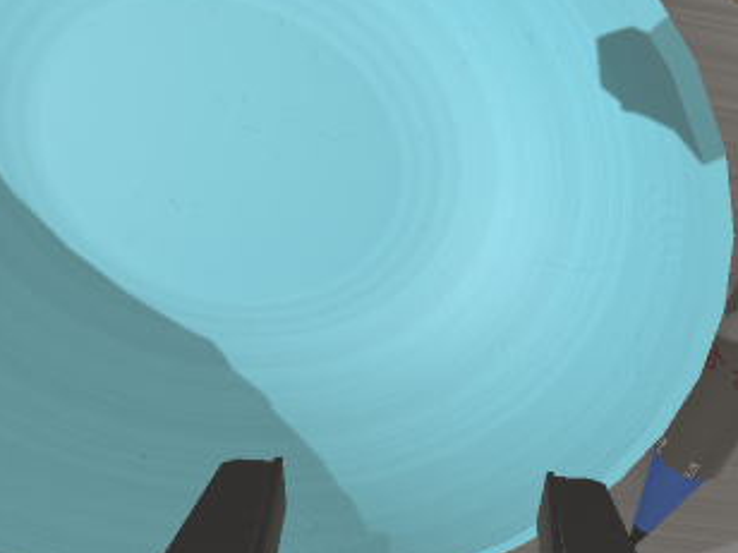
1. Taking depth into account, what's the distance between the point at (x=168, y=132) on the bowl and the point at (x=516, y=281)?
That's roughly 7.1 cm.
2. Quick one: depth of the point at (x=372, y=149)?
Somewhere near 15.9 cm.
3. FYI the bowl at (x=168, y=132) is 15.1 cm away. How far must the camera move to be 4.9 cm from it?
Going by the figure you gave, it's 10.2 cm.
